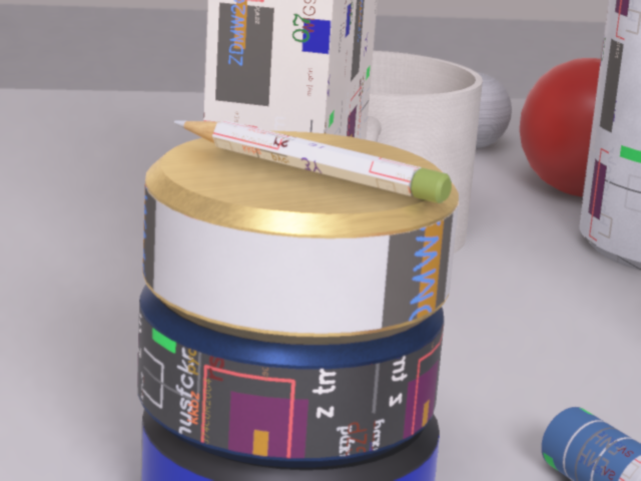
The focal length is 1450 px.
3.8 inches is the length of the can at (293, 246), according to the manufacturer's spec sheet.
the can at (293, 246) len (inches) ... 3.8
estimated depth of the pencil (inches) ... 17.7
